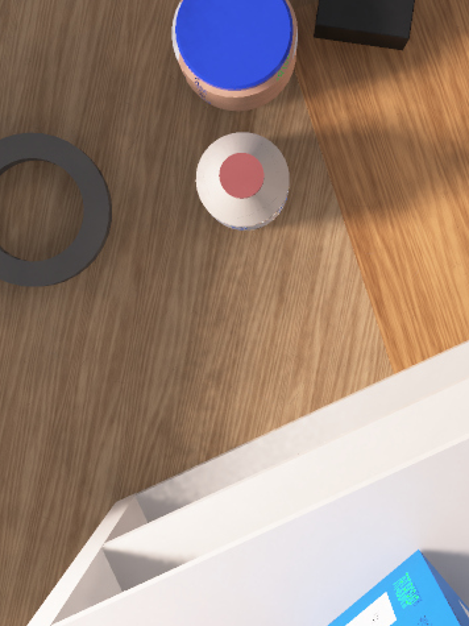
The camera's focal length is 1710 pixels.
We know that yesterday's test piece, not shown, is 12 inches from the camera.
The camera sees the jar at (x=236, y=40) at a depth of 45.9 inches.
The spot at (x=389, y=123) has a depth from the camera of 50.6 inches.
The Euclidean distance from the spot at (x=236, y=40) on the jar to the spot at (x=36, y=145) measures 7.5 inches.
